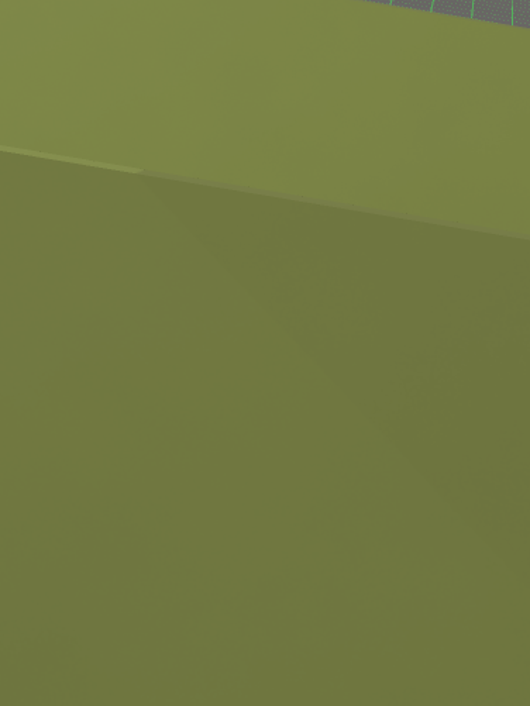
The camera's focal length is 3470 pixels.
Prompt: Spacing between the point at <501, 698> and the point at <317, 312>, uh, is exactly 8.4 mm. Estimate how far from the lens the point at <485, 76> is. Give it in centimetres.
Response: 104.6 cm

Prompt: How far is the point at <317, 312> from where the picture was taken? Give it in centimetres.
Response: 66.2 cm

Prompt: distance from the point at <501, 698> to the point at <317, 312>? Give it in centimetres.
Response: Roughly 8.4 cm. The 8.4 mm figure must have the wrong number or unit.

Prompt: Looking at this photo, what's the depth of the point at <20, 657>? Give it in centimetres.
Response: 67.7 cm

